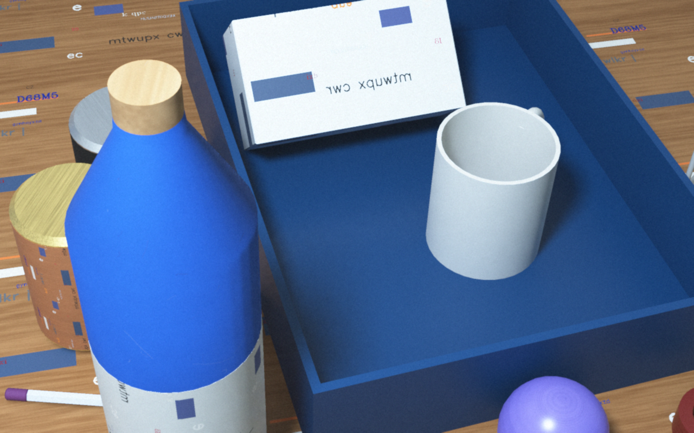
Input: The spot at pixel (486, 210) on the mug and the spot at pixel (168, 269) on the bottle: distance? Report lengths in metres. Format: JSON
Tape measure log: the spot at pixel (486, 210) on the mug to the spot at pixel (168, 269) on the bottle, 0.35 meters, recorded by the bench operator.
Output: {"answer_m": 0.35}
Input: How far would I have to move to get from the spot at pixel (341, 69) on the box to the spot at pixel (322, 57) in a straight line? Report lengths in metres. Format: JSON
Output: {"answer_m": 0.019}
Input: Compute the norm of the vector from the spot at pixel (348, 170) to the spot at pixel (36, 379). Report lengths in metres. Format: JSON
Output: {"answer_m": 0.317}
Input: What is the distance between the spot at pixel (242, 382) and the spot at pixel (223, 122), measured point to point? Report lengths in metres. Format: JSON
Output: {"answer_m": 0.313}
